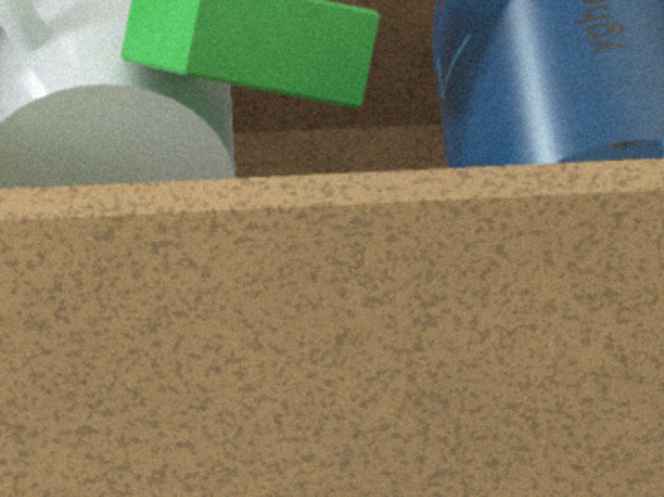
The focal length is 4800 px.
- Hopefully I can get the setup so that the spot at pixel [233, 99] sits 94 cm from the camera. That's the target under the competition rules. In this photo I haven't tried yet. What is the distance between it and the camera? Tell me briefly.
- 138.4 cm or so.
